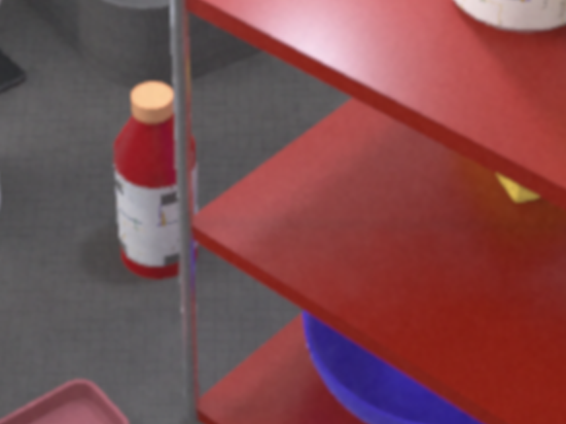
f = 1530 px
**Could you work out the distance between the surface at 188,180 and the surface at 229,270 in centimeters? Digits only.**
27.2

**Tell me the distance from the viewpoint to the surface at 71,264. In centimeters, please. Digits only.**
119

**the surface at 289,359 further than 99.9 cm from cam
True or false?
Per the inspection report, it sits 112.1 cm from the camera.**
true

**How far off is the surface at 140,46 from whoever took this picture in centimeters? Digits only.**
133.9

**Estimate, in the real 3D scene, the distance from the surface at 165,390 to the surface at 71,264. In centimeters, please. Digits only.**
15.2

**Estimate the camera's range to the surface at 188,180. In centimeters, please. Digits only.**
93.7

